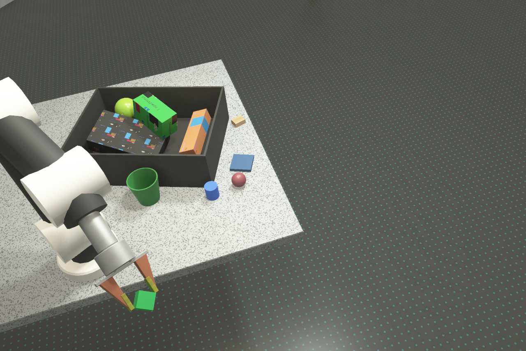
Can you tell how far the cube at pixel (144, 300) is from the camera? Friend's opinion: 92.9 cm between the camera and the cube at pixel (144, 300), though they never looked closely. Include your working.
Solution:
True size: about 3.7 cm
Opposite edges: (134, 299), (154, 302)
Apparent size = sqrt((154 - 134)^2 + (302 - 299)^2) = 20 px
Focal length: about 450 px
Depth = focal length * true size / apparent size = 450 * 3.7 / 20 = 83.2 cm
